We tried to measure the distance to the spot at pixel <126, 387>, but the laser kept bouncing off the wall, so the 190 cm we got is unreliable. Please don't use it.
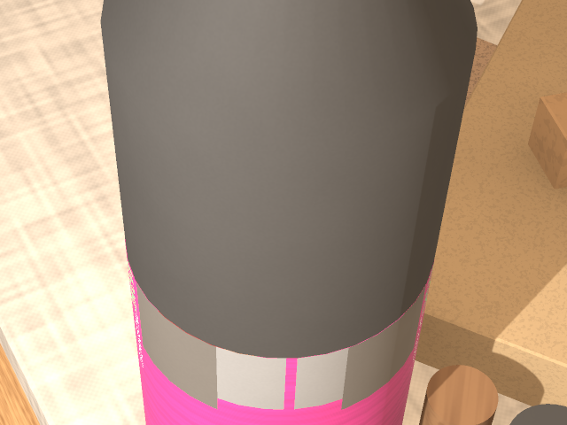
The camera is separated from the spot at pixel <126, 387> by 47.7 cm.
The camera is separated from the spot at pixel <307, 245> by 26.9 cm.
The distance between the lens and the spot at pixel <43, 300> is 50.6 cm.
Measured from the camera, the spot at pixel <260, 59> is 23.8 cm away.
